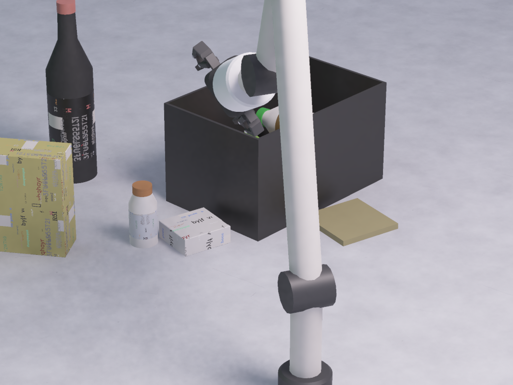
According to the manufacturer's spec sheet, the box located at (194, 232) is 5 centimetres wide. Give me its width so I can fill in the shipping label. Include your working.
Real size = 5.0 cm, as given
Answer: 5.0 cm
